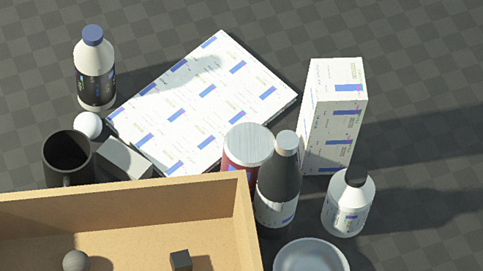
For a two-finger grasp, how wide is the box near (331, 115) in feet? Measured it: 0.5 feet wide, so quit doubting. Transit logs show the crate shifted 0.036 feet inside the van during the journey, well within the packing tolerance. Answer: 0.5 feet
